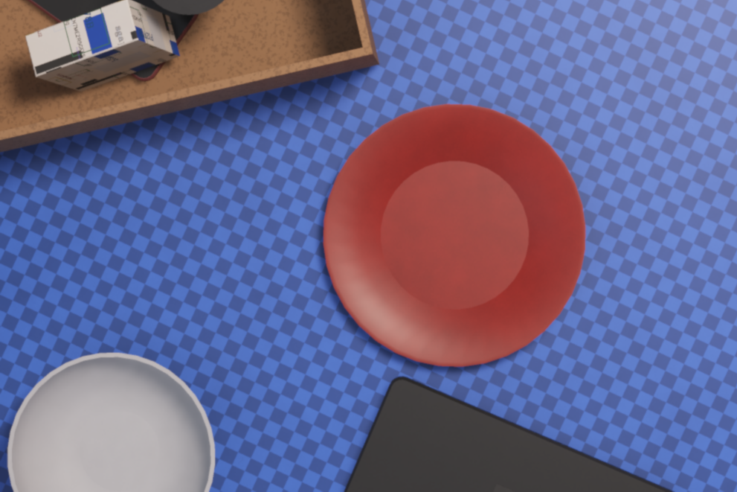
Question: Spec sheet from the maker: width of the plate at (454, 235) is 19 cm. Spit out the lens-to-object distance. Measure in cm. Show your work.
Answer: Actual size ≈ 19.0 cm, as given
Endpoints: (330, 276), (578, 194)
Size in the image = √((578 − 330)² + (276 − 194)²) = 261 px
Focal length ≈ 2510 px
Distance = focal length × actual size / size in the image = 2510 × 19.0 / 261 = 182.7 cm
